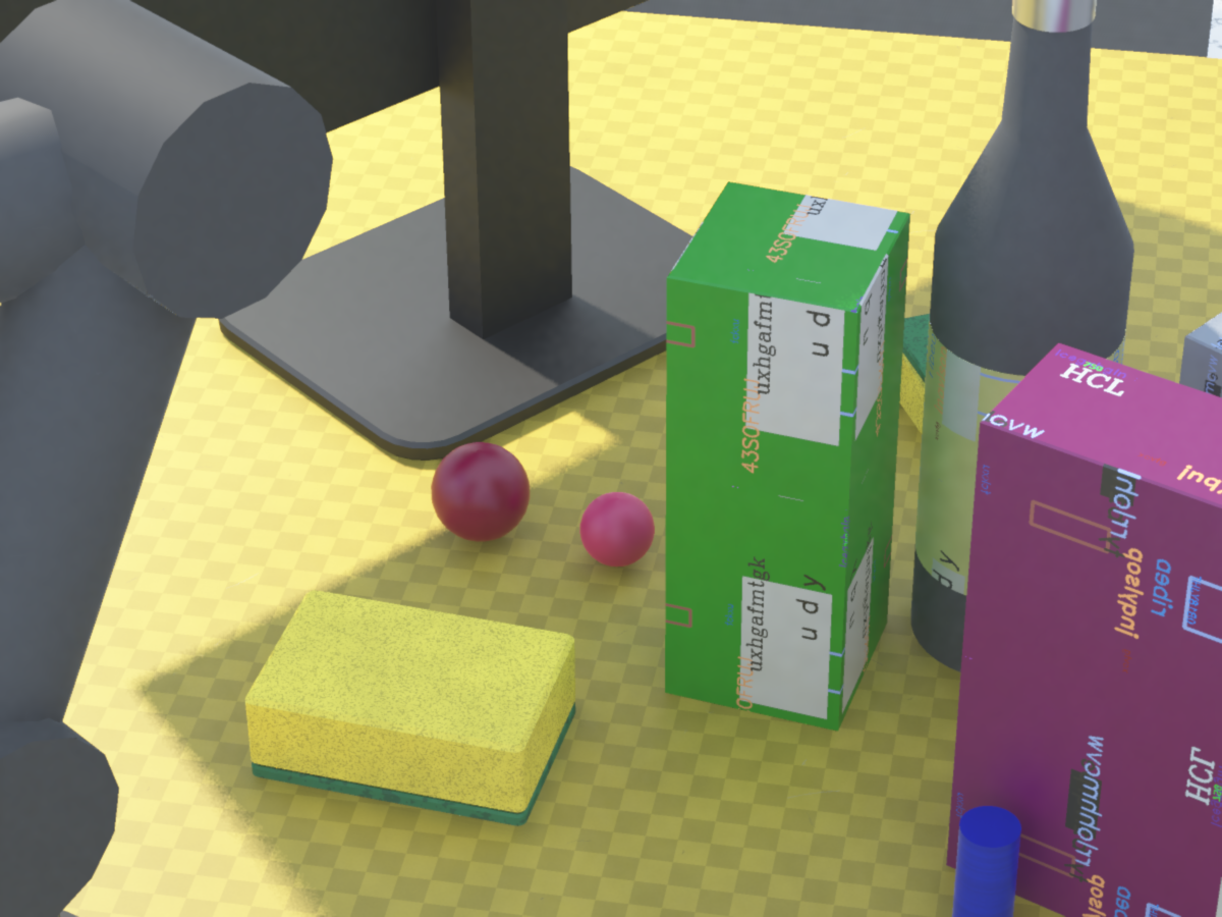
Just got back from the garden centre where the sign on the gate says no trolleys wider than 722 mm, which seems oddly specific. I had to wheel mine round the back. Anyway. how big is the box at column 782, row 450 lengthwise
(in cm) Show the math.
Distance from the camera ≈ 122.0 cm
Edges: (762, 713), (792, 192)
Span in pixels = √((792 − 762)² + (713 − 192)²) = 522 px
Focal length ≈ 3120 px
Actual span = distance from the camera × span in pixels / focal length = 122.0 × 522 / 3120 = 20.4 cm
